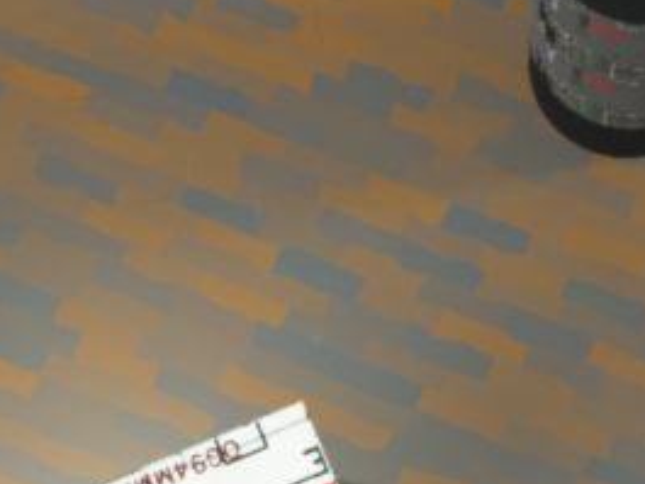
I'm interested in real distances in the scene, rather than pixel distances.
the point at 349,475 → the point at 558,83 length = 18.9 cm
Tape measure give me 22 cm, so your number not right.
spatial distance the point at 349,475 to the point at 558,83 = 22 cm
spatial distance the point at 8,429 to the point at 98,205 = 12.4 cm
